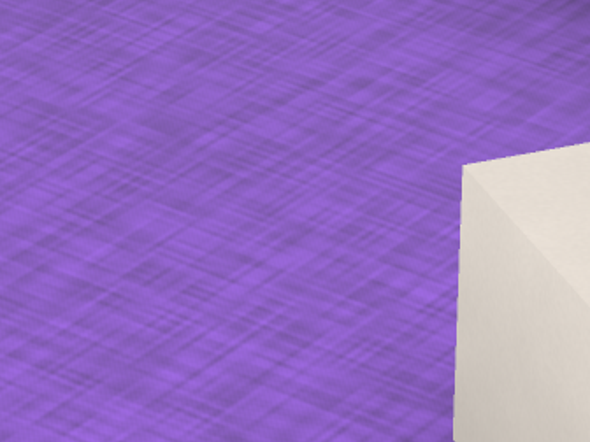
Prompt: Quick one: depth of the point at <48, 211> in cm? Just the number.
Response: 51.8

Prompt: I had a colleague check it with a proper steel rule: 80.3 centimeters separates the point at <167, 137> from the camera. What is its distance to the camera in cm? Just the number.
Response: 80.3

